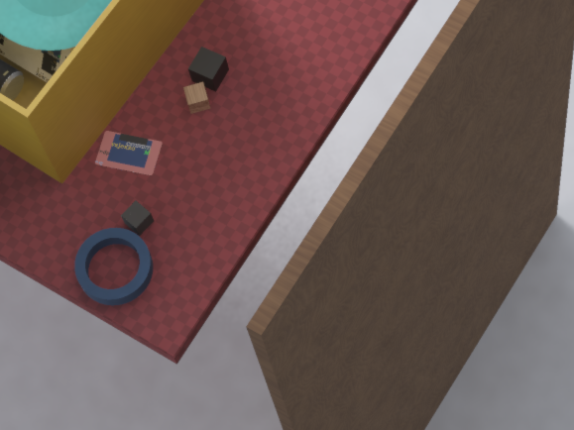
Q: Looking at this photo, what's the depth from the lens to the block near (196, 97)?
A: About 260 centimetres.
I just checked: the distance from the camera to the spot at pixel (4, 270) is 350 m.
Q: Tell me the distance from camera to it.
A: 350 m can't be right. It looks like about 347 centimetres.
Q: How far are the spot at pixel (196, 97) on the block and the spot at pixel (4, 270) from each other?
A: About 100 centimetres.
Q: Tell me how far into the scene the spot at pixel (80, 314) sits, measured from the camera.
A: About 342 centimetres.
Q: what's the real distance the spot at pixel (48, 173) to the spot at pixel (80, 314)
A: About 85 centimetres.
